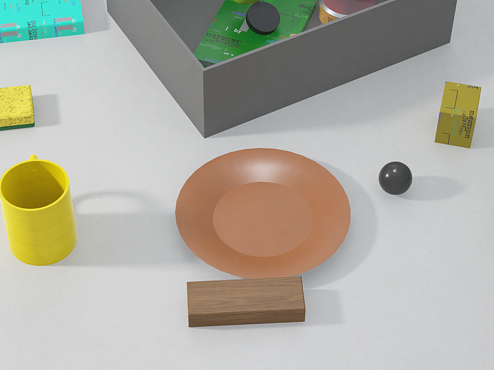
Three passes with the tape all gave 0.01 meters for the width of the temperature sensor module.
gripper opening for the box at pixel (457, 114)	0.05 meters
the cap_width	0.05 meters
